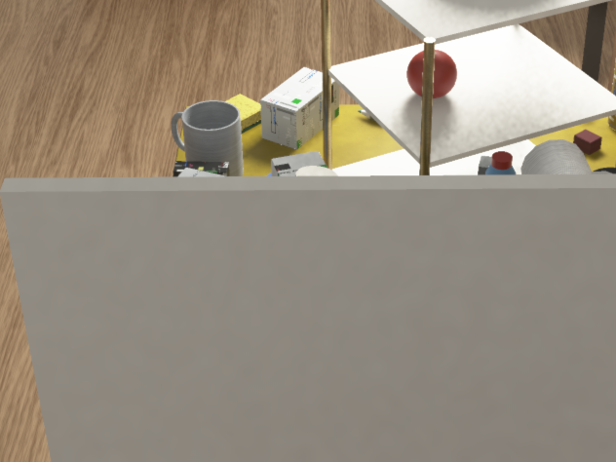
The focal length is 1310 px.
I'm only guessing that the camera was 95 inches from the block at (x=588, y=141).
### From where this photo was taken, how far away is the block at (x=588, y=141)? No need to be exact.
81 inches

